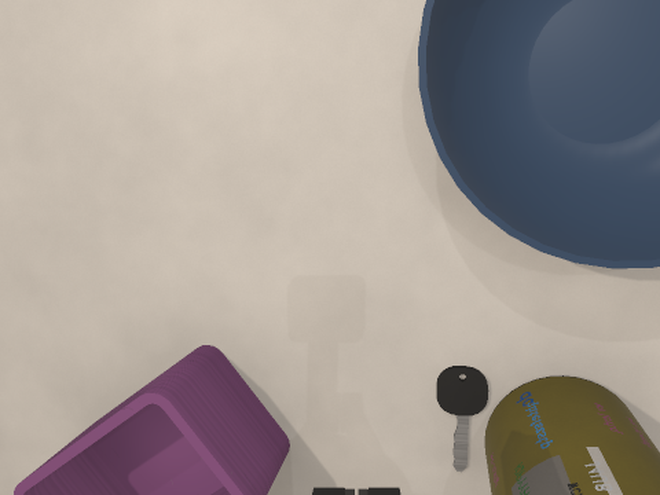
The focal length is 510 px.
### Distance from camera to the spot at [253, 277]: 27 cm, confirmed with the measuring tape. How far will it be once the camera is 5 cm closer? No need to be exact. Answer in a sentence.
It works out to 22 cm.

